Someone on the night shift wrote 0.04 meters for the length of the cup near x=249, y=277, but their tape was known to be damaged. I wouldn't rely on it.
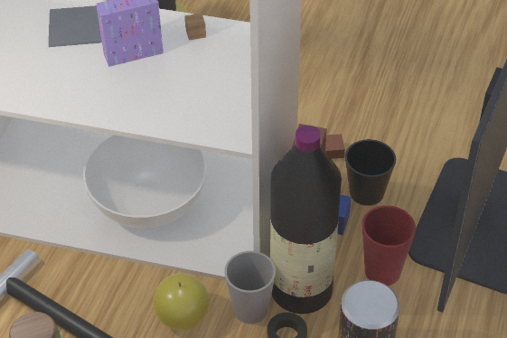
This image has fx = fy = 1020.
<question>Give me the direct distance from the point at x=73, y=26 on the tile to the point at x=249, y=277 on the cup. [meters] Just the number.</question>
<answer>0.42</answer>
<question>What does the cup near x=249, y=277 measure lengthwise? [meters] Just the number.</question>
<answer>0.1</answer>
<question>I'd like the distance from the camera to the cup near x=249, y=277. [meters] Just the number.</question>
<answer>1.4</answer>
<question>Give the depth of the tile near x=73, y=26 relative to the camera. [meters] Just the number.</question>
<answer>1.42</answer>
